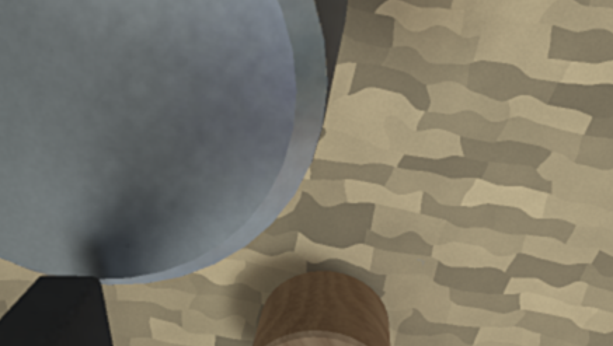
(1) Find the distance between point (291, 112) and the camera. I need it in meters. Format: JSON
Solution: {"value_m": 0.076}
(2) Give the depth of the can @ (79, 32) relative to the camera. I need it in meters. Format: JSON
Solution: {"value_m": 0.074}
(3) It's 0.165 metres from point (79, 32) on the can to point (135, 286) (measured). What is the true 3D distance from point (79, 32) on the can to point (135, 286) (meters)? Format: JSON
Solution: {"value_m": 0.165}
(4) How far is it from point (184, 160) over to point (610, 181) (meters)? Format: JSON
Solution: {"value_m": 0.162}
